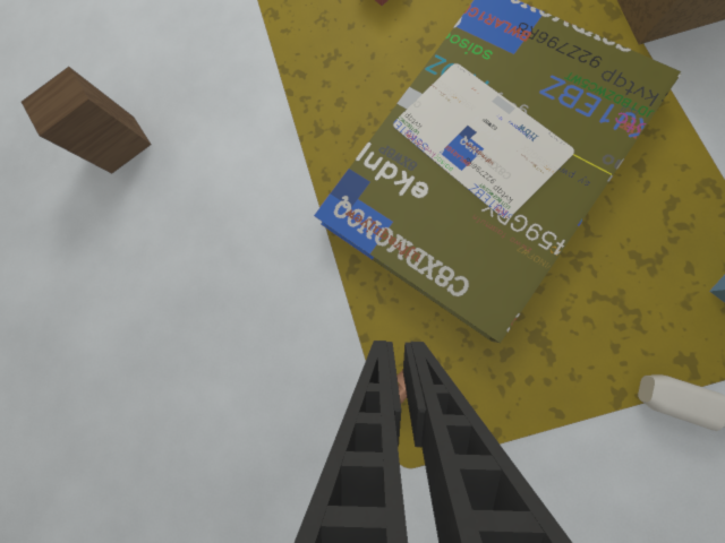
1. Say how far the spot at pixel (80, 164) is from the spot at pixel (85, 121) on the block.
It comes to 59mm.
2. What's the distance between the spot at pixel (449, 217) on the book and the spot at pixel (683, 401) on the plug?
I'd say 139mm.
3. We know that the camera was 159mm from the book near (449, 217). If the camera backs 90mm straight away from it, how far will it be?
Going by the figure you gave, it's 249mm.
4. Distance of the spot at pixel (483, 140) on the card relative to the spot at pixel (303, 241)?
It comes to 112mm.
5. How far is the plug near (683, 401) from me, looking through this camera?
That's 136mm.
